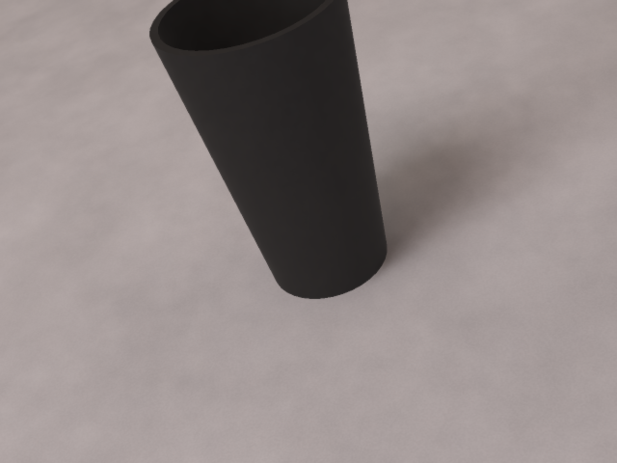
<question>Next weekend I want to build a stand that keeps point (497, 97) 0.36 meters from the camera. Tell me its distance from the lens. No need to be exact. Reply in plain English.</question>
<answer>Its depth is about 0.43 meters.</answer>
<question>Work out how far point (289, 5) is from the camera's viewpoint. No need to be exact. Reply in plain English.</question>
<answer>Around 0.34 meters.</answer>
